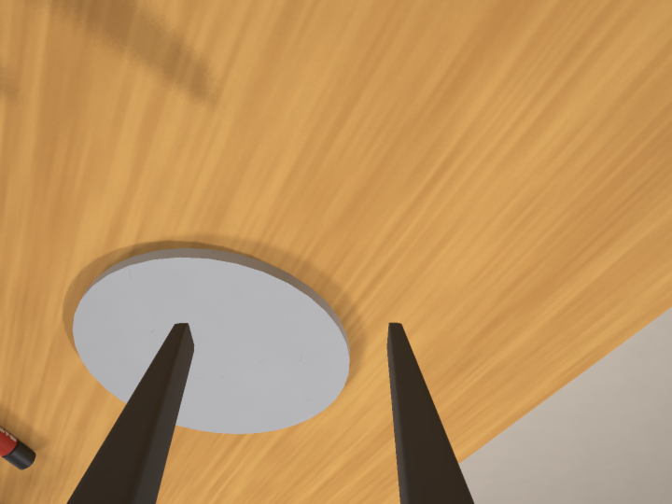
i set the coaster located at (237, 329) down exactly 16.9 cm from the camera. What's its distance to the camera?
16.9 cm

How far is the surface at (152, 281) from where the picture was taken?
about 15.7 cm

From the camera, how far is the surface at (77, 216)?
about 14.7 cm

